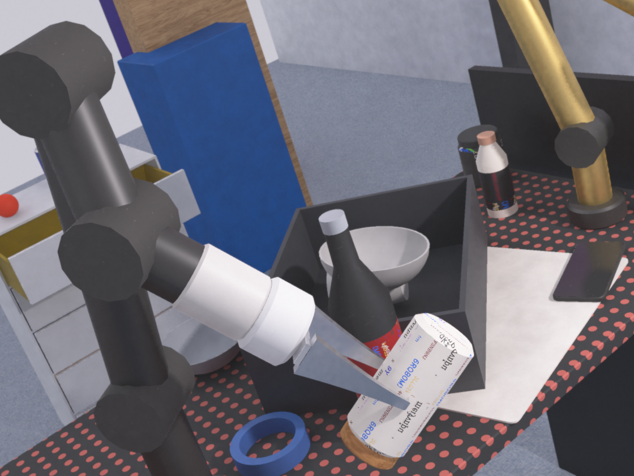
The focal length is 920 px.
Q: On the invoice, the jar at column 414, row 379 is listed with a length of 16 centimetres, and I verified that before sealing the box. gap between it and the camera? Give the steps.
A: True size = 16.0 cm (as stated)
Endpoints: (360, 459), (450, 325)
Size in pixels = sqrt((450 - 360)^2 + (459 - 325)^2) = 161 px
Depth = focal length * true size / size in pixels = 920 * 16.0 / 161 = 91.4 cm
